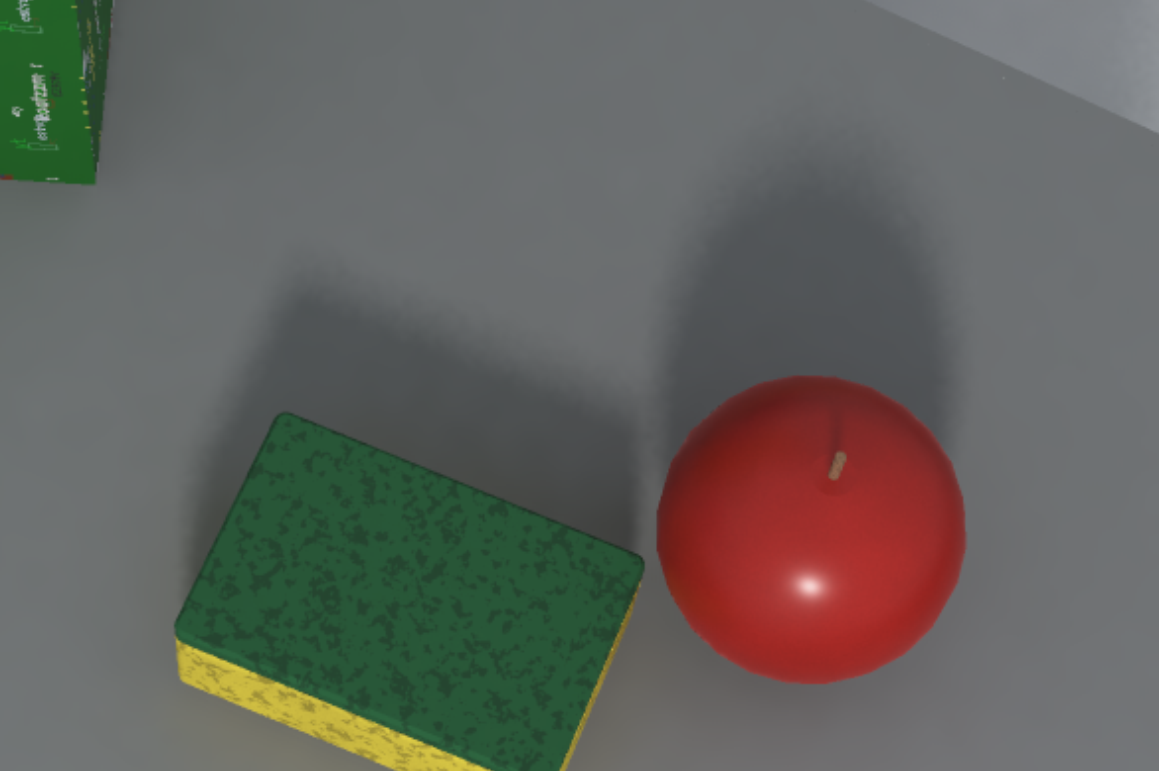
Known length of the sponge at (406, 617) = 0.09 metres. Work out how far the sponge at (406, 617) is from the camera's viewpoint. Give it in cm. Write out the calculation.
Actual size ≈ 9.0 cm, as given
Edges: (216, 537), (596, 695)
Size in the image = √((596 − 216)² + (695 − 537)²) = 412 px
Focal length ≈ 3170 px
Depth = focal length × actual size ÷ size in the image = 3170 × 9.0 ÷ 412 = 69.2 cm
